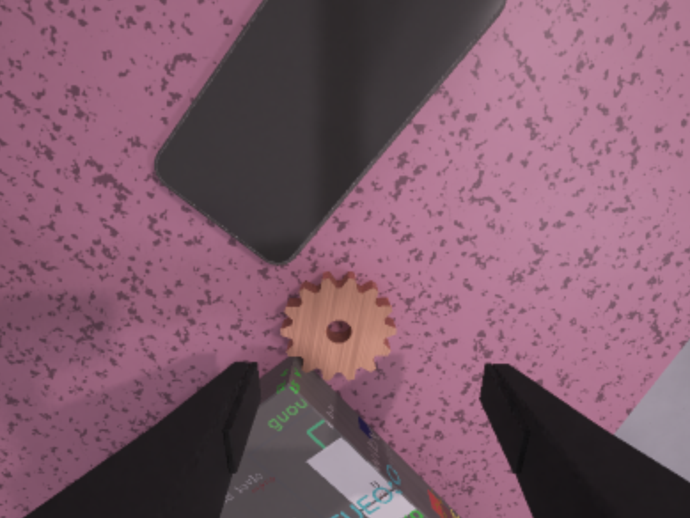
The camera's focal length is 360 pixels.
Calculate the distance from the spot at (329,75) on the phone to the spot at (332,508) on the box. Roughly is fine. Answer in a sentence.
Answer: Going straight from the spot at (329,75) on the phone to the spot at (332,508) on the box covers 20 cm.
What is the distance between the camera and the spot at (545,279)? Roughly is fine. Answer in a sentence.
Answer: The spot at (545,279) has a depth from the camera of 17 cm.
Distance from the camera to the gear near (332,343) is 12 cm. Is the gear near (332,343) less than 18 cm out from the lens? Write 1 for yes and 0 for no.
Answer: 1
